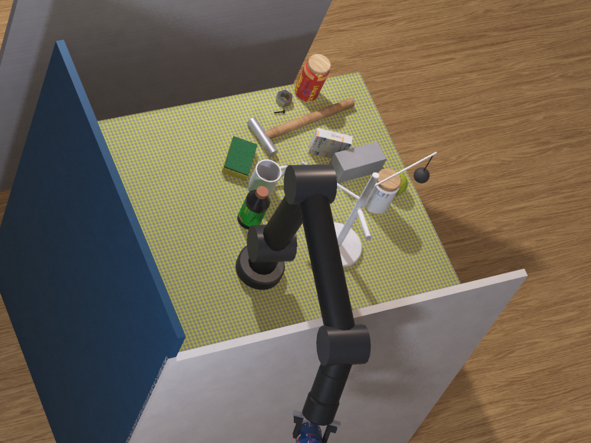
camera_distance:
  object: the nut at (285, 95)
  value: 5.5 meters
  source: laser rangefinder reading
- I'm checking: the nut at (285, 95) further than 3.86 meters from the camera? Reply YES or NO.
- YES.
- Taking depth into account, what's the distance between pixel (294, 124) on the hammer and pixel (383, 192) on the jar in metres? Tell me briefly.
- Straight line: 0.31 meters.
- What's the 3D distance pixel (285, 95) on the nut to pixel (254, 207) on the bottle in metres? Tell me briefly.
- Straight line: 0.44 meters.
